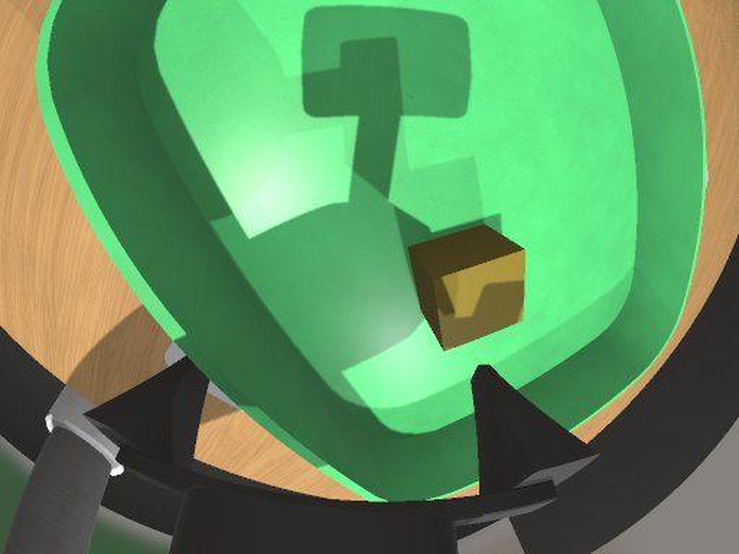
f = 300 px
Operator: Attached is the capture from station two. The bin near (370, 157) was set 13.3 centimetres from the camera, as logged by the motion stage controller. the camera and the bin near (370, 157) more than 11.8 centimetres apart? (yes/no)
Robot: Yes.
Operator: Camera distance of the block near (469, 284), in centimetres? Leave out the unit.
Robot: 12.6
